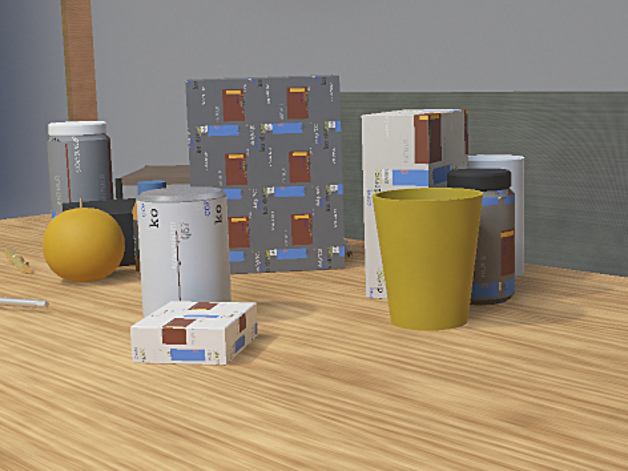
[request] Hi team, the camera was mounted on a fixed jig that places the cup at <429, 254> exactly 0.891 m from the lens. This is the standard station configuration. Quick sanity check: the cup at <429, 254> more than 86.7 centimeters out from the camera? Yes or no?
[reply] Yes.
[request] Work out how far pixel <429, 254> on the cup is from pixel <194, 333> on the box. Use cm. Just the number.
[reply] 20.1
